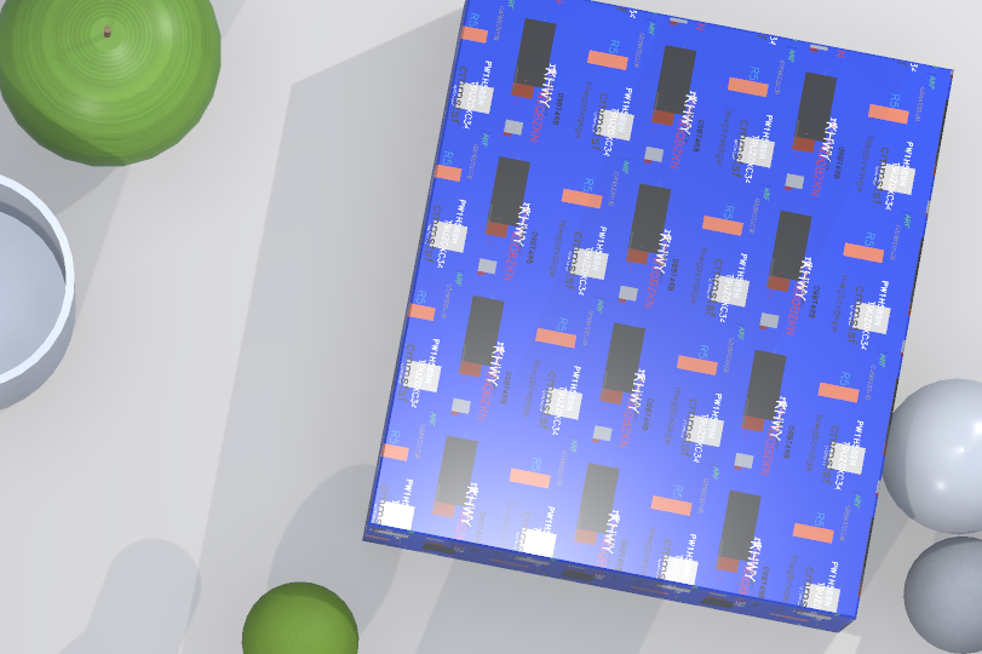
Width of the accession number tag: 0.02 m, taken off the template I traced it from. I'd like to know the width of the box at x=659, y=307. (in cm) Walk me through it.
Distance from the camera ~ 241.8 cm
Endpoints: (415, 259), (903, 352)
Apparent size = sqrt((903 - 415)**2 + (352 - 259)**2) = 497 px
Focal length ~ 6680 px
Physical size = distance from the camera * apparent size / focal length = 241.8 * 497 / 6680 = 18.0 cm
